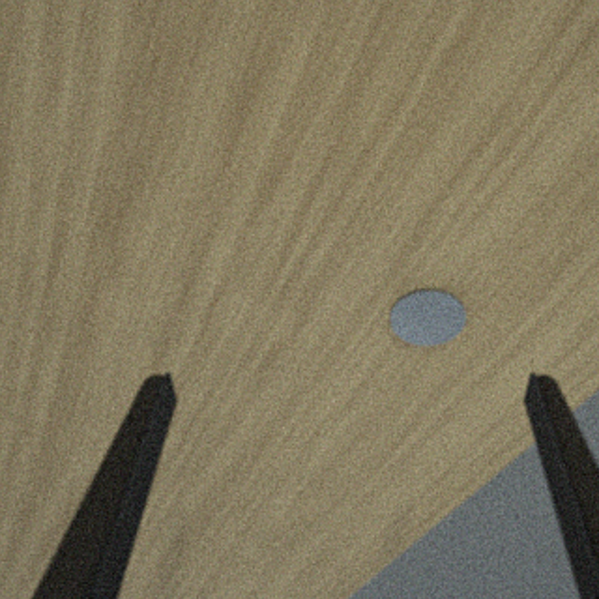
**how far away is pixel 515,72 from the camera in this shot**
Around 4.8 inches.

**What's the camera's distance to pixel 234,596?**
Around 12.5 inches.

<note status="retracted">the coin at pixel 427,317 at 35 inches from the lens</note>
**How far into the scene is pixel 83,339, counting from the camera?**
Around 7.7 inches.

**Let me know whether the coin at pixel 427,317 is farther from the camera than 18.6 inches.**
No.

